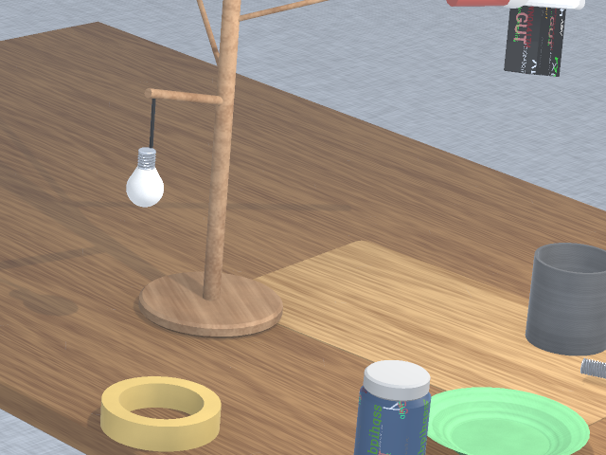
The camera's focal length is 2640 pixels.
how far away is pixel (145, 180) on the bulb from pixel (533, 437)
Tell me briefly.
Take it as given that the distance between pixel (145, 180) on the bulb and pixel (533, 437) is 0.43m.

0.43m, as you mentioned.

